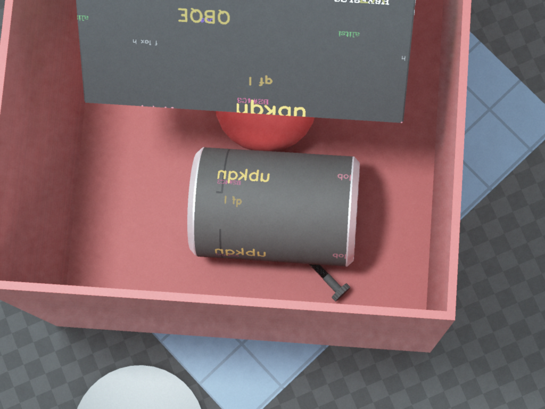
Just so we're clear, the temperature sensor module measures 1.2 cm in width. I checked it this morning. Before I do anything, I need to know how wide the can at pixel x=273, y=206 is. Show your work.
Depth ≈ 91.0 cm
Edges: (269, 261), (275, 152)
Size in pixels = √((275 − 269)² + (261 − 152)²) = 109 px
Focal length ≈ 1370 px
True size = depth × size in pixels / focal length = 91.0 × 109 / 1370 = 7.2 cm
